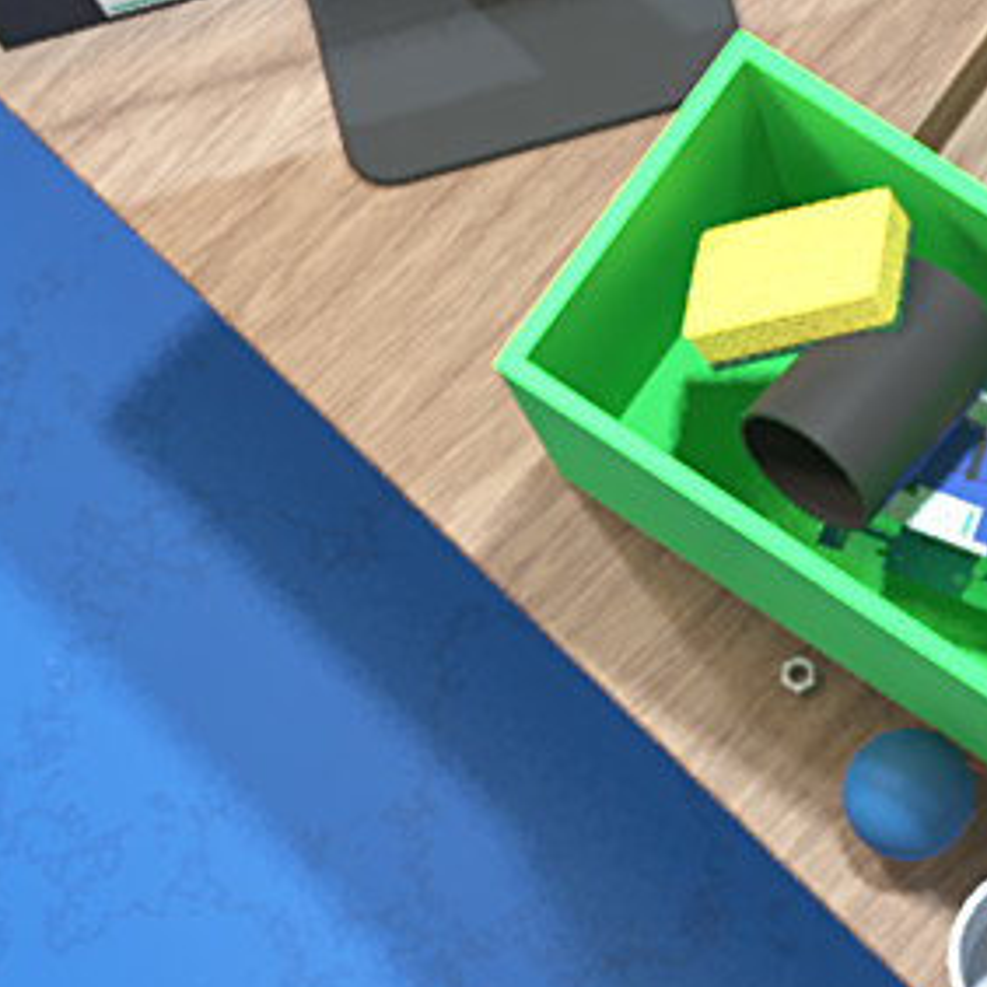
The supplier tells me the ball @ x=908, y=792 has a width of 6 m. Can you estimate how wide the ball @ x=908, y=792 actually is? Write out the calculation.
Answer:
6 m can't be right, so I'll go by the picture.
Depth ≈ 202.4 cm
Endpoints: (845, 794), (974, 794)
Span in pixels = 974 − 845 = 129 px
Focal length ≈ 4080 px
True span = depth × span in pixels ÷ focal length = 202.4 × 129 ÷ 4080 = 6.4 cm
